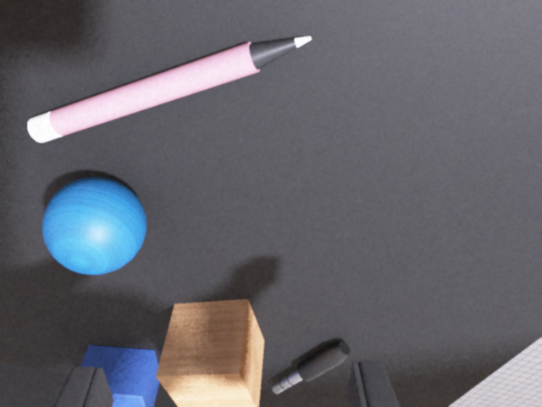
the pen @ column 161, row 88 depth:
139 millimetres.
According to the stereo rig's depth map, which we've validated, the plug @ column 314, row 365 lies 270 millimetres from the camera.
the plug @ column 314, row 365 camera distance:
270 millimetres.
